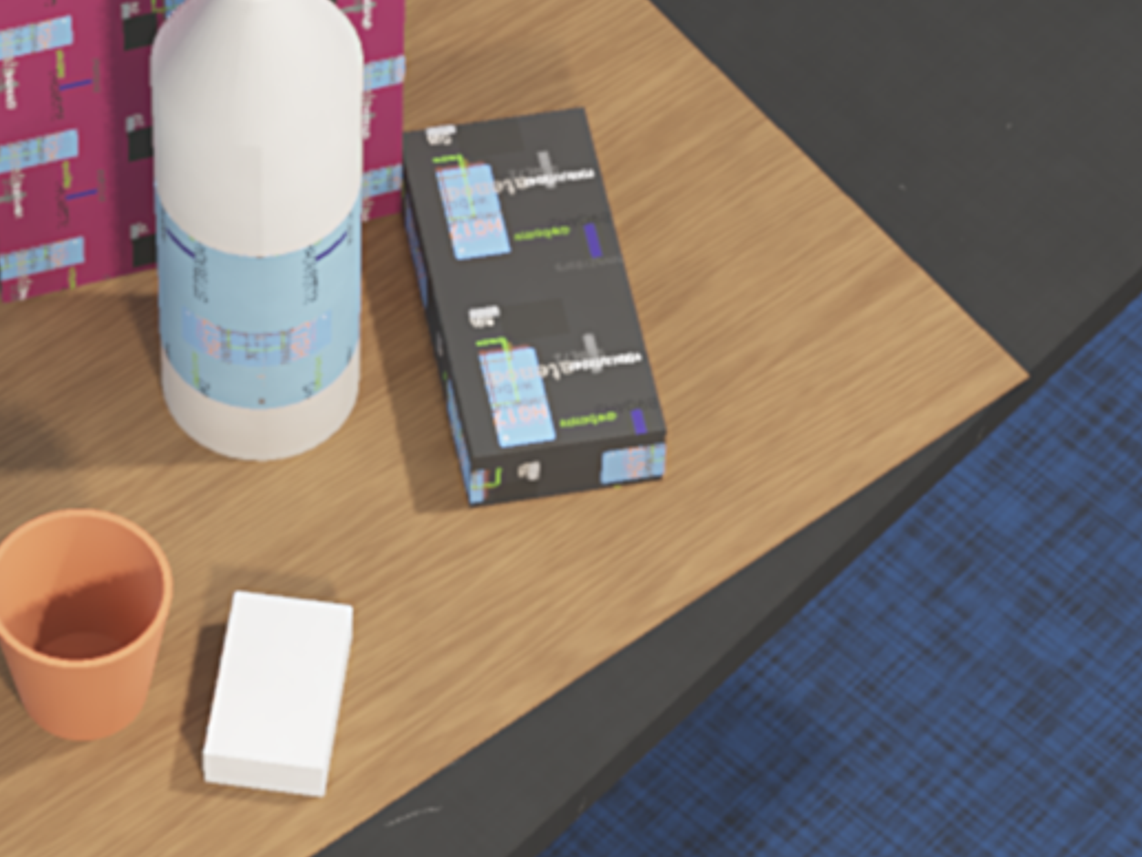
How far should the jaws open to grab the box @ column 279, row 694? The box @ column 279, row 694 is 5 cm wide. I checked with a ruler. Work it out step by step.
True size = 5.0 cm (given)
There's nothing to calculate: the width is 5.0 cm.
